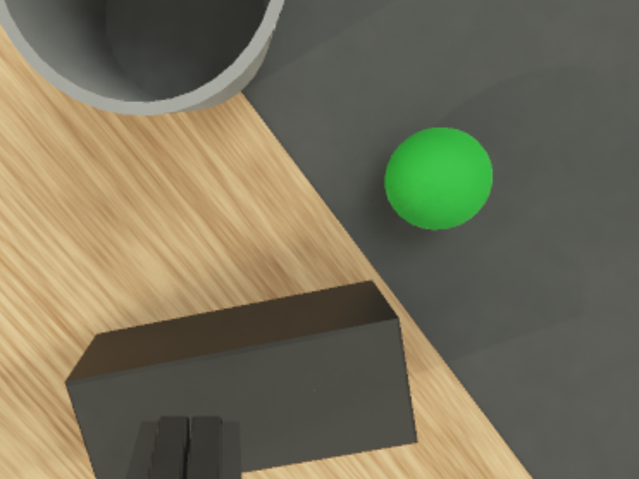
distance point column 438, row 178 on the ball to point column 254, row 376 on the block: 3.9in.
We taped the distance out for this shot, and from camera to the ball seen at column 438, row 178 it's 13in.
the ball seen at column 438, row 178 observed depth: 13in.
